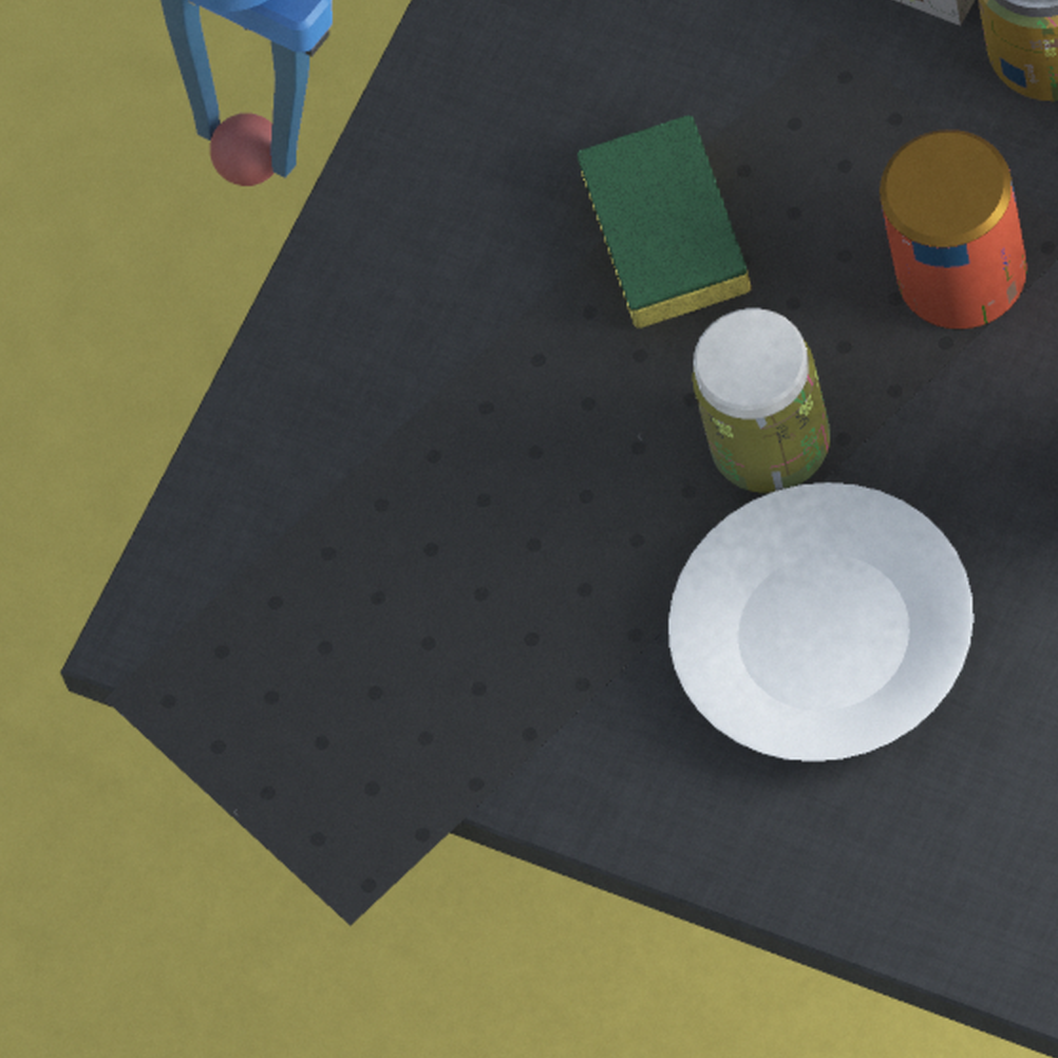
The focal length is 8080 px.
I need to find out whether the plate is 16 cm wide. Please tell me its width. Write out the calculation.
Distance from the camera ≈ 449.4 cm
Endpoints: (669, 622), (971, 622)
Span in pixels = 971 - 669 = 302 px
Real span = distance from the camera · span in pixels / focal length = 449.4 · 302 / 8080 = 16.8 cm
